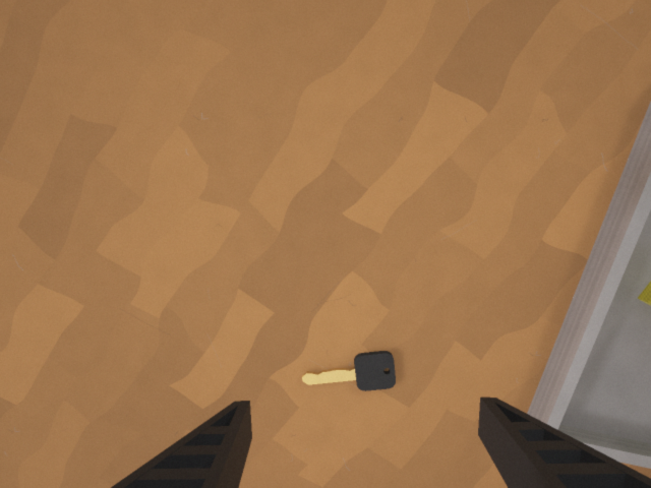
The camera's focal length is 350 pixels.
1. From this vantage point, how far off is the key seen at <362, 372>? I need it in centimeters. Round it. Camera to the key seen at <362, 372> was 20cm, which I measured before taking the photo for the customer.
20cm
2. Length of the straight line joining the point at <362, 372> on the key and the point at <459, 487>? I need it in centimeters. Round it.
10cm
